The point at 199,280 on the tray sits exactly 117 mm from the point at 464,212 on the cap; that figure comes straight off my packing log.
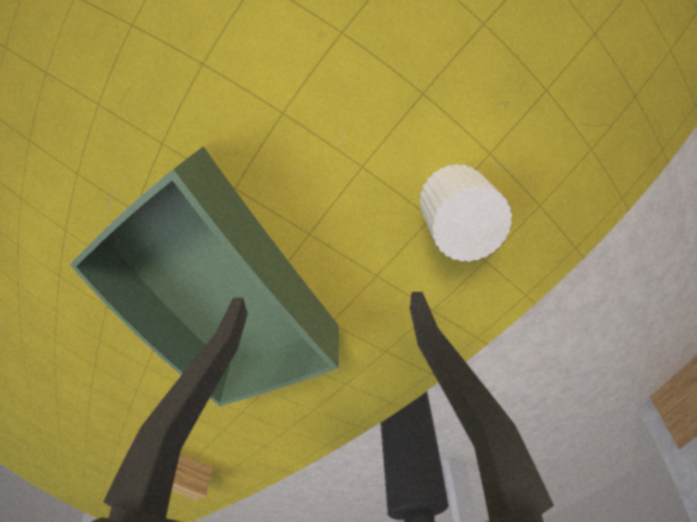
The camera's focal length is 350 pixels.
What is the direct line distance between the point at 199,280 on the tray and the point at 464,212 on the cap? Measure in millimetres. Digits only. 117
